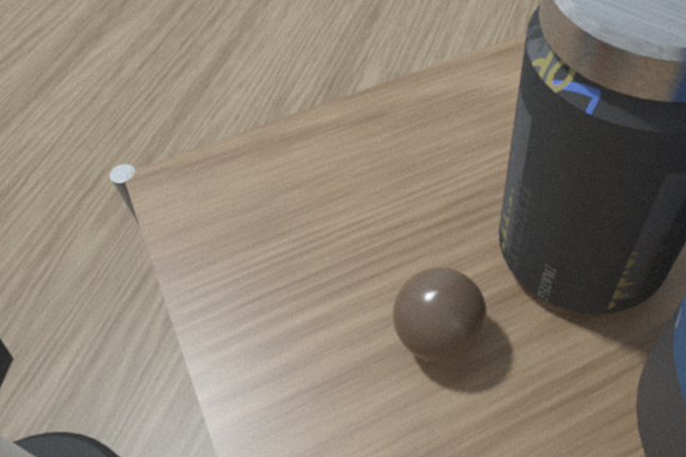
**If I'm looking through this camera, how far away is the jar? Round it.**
15 centimeters

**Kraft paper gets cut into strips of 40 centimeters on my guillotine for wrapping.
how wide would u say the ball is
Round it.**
3 centimeters

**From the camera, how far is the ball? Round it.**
19 centimeters

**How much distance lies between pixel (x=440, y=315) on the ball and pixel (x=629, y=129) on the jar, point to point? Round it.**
8 centimeters

